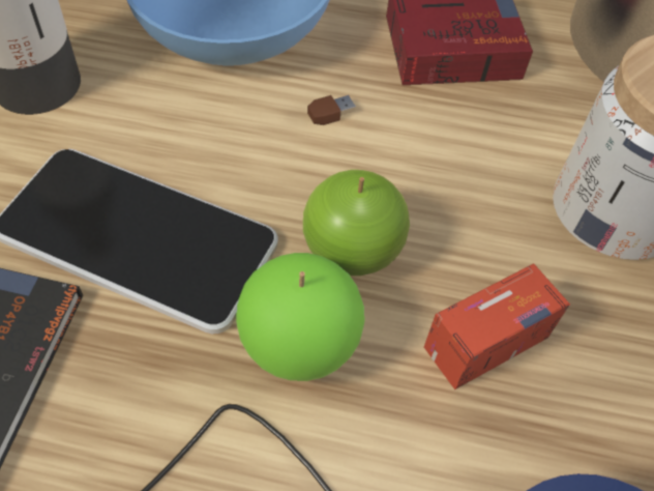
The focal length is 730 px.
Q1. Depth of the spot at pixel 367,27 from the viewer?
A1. 549 millimeters

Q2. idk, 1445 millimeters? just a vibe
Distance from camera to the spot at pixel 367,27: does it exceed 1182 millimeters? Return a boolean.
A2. false

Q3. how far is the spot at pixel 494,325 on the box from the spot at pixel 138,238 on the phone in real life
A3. 205 millimeters

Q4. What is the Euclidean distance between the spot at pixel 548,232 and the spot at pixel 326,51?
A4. 207 millimeters

